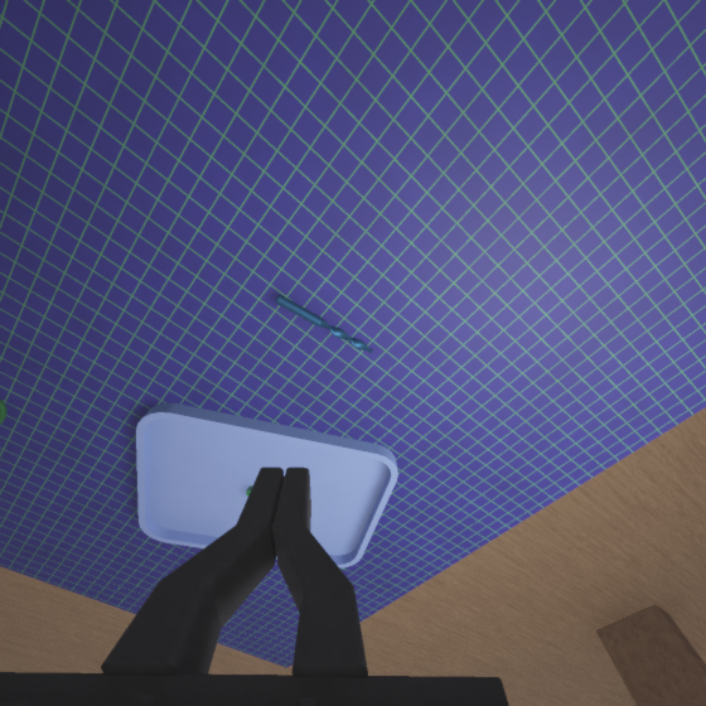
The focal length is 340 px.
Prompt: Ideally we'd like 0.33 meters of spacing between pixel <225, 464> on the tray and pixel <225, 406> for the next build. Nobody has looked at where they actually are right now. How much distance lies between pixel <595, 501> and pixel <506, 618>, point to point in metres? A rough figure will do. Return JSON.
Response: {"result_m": 1.07}

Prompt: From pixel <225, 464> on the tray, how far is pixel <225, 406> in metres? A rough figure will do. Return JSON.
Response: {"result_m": 0.08}

